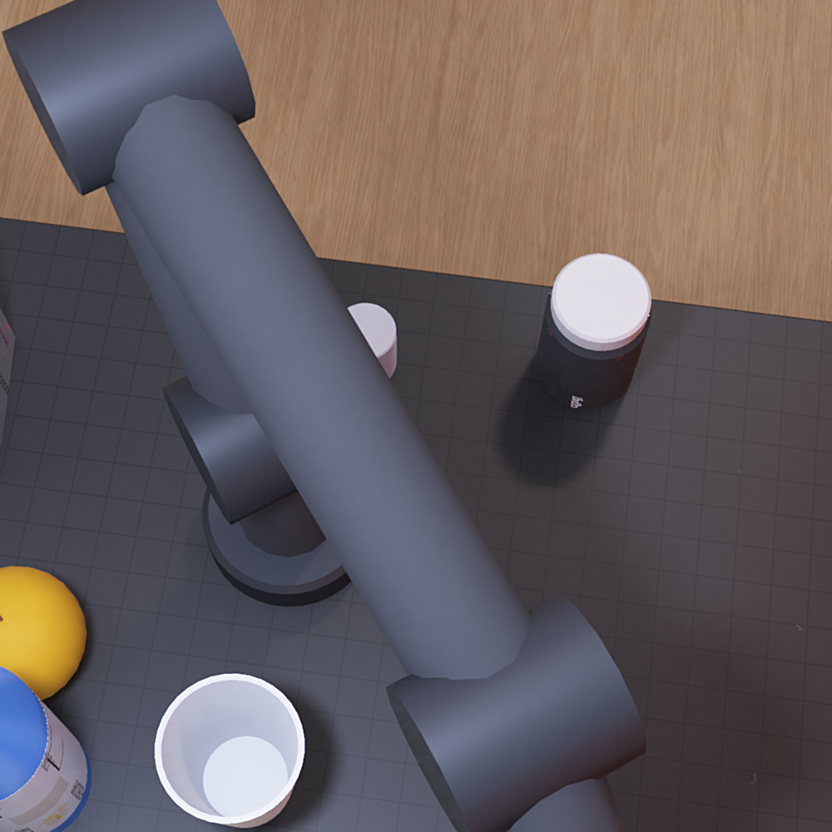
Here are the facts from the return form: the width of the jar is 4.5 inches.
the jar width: 4.5 inches
